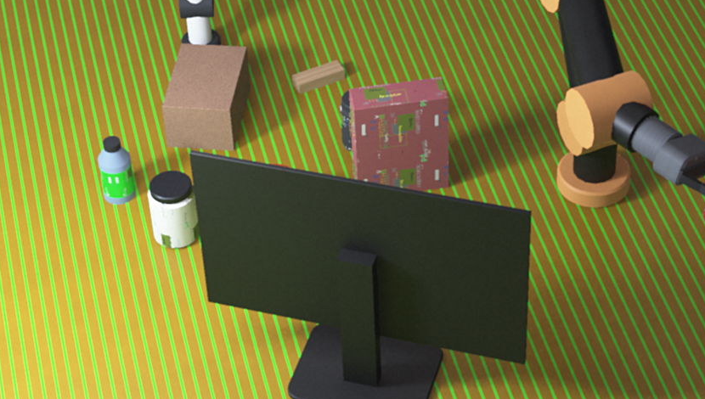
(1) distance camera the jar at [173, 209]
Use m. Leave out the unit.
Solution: 3.23
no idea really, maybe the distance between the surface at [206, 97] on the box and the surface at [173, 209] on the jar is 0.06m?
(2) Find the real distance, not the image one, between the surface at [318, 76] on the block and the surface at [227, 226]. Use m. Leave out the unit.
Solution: 0.72
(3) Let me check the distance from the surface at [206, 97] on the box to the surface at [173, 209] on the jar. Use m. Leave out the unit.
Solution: 0.29
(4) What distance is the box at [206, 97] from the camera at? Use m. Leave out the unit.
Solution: 3.44
